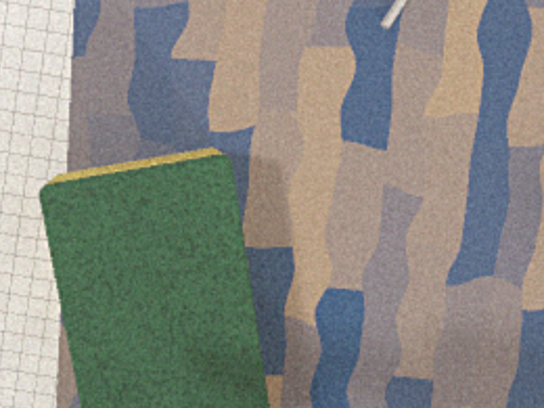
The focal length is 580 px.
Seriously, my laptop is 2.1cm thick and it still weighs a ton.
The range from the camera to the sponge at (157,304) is 20.3cm.
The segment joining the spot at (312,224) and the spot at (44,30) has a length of 13.2cm.
